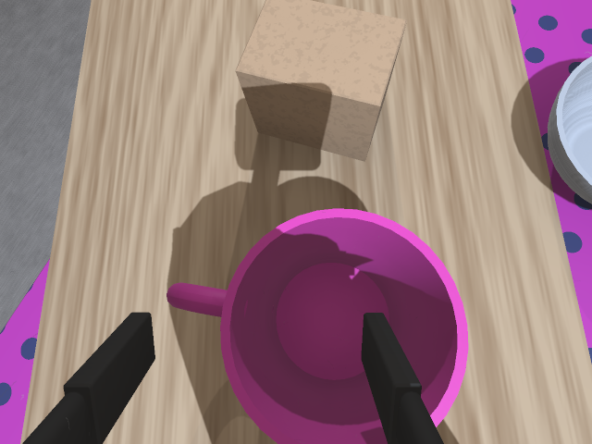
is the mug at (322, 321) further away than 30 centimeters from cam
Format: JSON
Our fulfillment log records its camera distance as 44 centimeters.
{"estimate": true}

